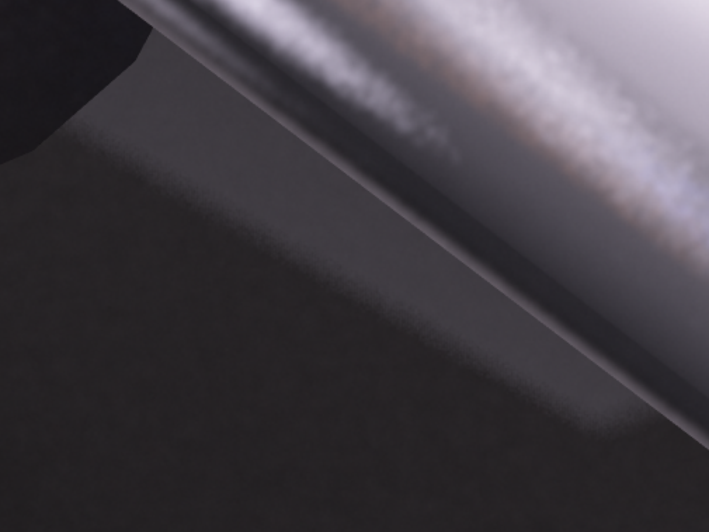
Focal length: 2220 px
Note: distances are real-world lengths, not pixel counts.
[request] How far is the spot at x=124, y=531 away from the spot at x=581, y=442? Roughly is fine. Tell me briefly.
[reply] Close to 14 centimeters.
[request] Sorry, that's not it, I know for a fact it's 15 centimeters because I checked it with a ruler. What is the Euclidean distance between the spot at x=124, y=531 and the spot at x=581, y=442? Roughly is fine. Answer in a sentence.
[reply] It comes to 15 centimeters.
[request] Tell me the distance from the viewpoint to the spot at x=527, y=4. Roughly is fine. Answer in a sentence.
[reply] The camera is 28 centimeters from the spot at x=527, y=4.
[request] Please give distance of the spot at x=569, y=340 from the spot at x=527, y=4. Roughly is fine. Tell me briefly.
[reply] 6 centimeters
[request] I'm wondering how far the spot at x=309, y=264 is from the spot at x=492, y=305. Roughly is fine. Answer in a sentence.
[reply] It comes to 6 centimeters.
